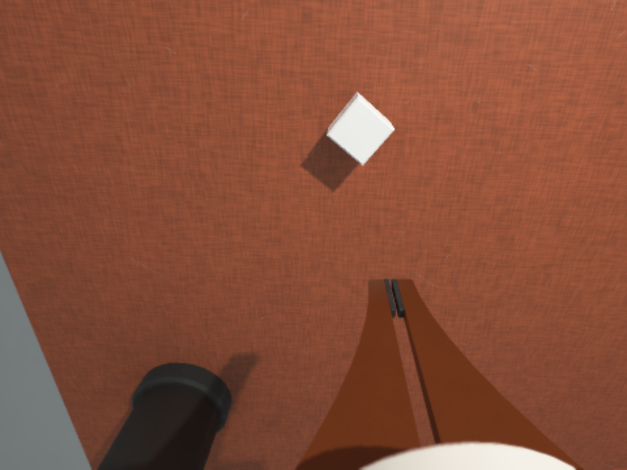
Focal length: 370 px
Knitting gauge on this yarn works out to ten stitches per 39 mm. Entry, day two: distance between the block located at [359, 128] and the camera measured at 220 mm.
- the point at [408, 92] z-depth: 235 mm.
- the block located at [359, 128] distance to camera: 220 mm.
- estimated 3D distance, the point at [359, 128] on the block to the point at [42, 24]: 204 mm.
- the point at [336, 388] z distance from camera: 359 mm.
